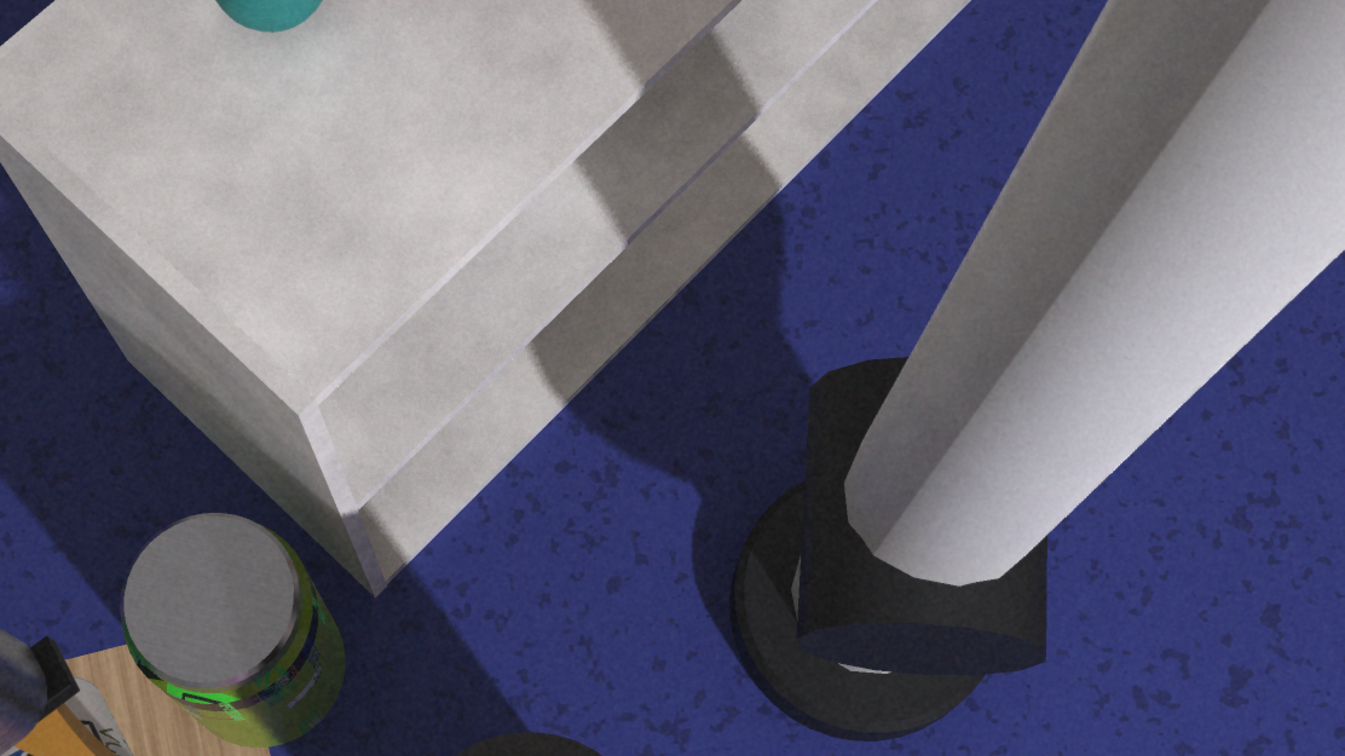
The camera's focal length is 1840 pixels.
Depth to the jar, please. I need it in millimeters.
732 millimetres.

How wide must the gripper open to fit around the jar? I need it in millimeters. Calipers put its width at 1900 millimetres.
I think there's been a mix-up: it looks like 75 millimetres, not 1900 millimetres.

